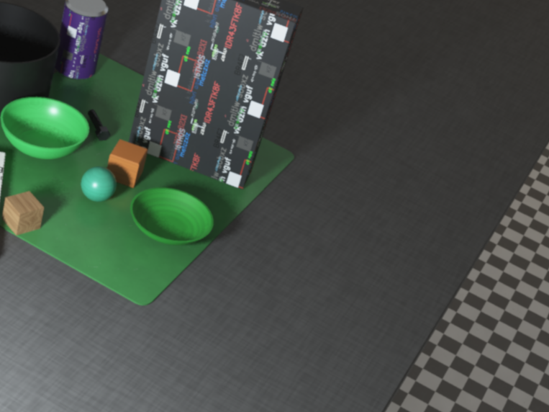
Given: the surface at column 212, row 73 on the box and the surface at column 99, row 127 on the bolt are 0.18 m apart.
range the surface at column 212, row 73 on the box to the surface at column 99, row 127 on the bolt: 0.18 m
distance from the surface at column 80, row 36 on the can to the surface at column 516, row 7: 0.95 m
